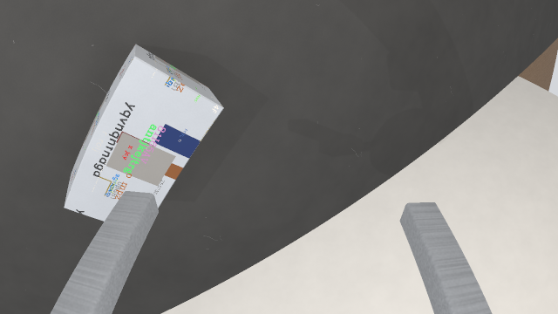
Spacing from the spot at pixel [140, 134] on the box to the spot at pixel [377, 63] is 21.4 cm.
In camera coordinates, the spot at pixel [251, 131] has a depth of 23.1 cm.
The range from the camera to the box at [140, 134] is 14.9 cm.
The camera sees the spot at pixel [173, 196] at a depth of 22.9 cm.
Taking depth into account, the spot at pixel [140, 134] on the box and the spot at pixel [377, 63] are 21.4 cm apart.
